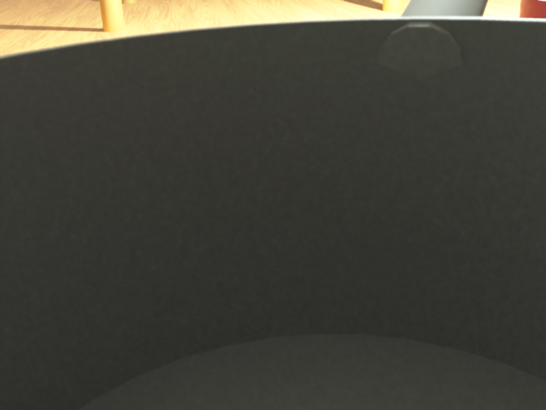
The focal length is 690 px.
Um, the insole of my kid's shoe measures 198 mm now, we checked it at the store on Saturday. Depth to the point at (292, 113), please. 185 mm
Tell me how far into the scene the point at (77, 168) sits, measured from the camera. 167 mm
